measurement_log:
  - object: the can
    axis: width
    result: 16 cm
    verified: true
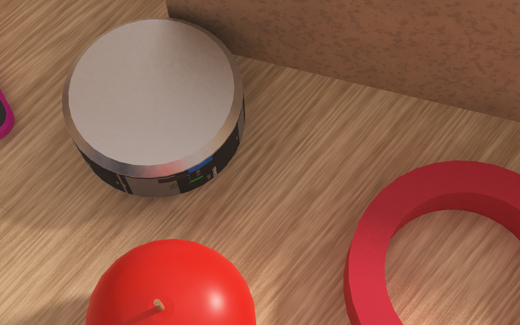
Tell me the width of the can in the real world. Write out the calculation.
Physical span ~ 16.0 cm (given)
No estimate is needed, so the answer is 16.0 cm.
